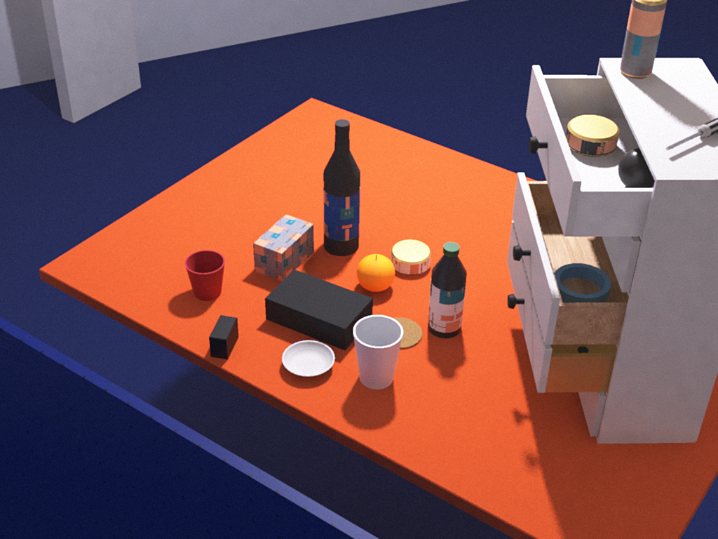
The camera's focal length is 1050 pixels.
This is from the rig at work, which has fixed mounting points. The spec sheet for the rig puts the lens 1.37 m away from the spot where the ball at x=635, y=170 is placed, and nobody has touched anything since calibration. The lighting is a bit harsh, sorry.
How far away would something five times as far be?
Going by the figure you gave, it's 6.85 m.
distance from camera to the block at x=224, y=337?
The depth is 1.65 m.
